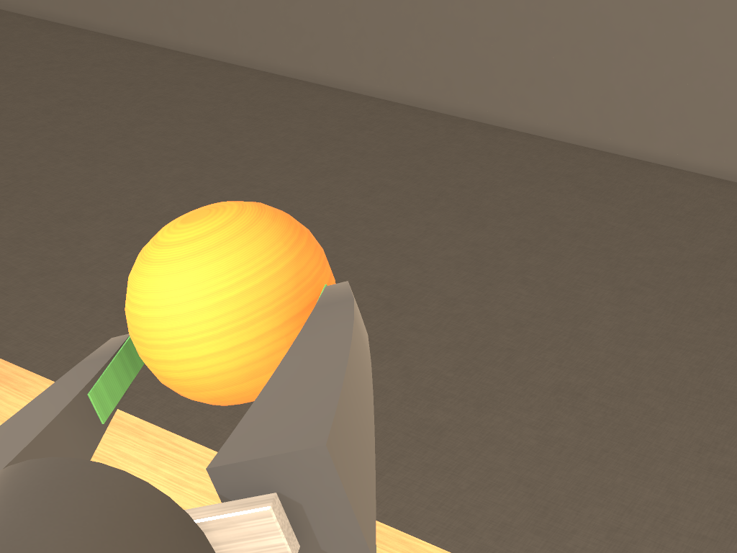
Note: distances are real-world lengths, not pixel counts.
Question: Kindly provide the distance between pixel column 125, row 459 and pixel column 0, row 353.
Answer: 206.7cm.

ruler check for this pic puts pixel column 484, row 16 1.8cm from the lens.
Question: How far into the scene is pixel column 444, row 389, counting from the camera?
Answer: 250.5cm.

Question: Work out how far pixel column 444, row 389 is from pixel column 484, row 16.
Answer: 182.9cm.

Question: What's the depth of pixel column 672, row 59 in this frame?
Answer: 361cm.

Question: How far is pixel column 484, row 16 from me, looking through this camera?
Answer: 1.8cm can't be right. It looks like about 393.9cm.

